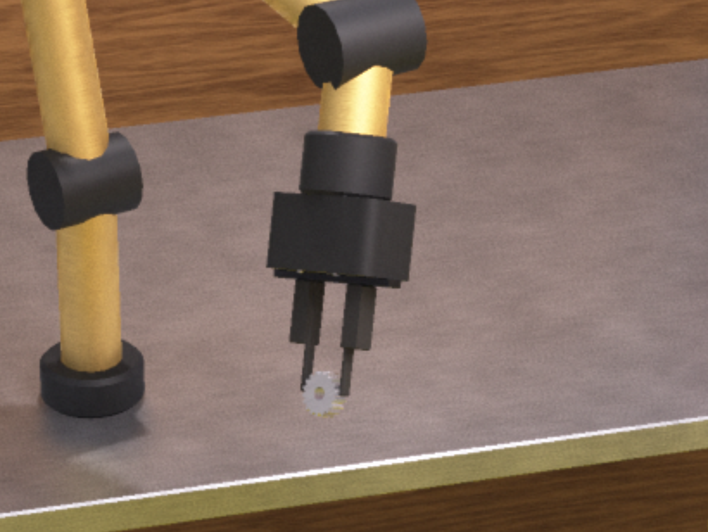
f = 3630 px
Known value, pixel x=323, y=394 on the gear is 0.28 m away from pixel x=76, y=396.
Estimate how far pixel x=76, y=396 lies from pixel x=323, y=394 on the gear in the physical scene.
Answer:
0.28 m
